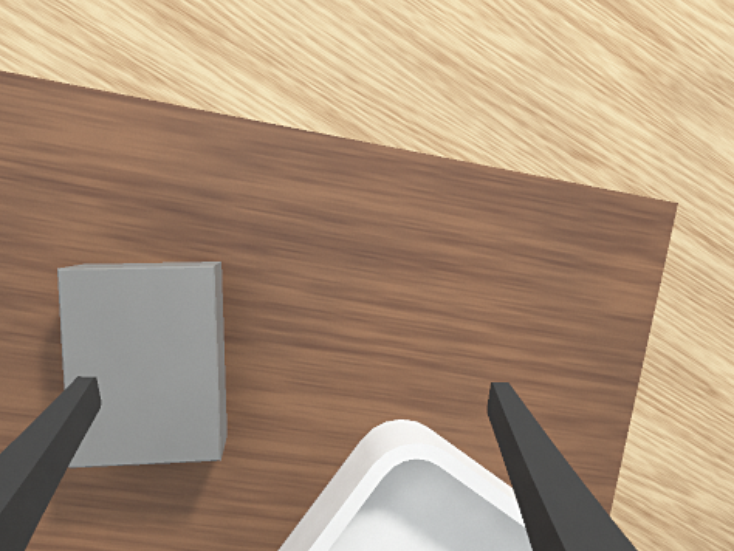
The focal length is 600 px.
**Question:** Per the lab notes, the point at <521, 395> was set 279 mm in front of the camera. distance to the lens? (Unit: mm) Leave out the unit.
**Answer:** 279

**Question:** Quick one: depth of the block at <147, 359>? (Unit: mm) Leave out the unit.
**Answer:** 223

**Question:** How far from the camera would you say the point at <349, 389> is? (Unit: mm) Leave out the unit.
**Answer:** 267

